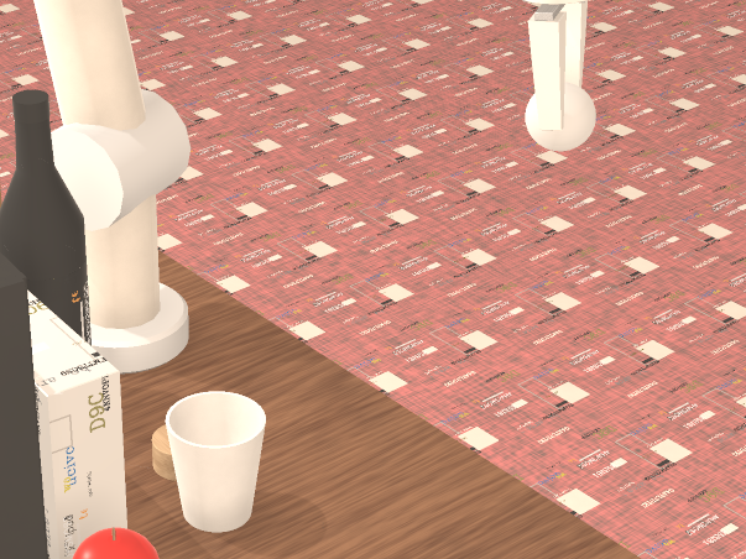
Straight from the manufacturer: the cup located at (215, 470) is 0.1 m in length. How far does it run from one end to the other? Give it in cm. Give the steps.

Actual size = 10.0 cm (from the question)
So the length is 10.0 cm.
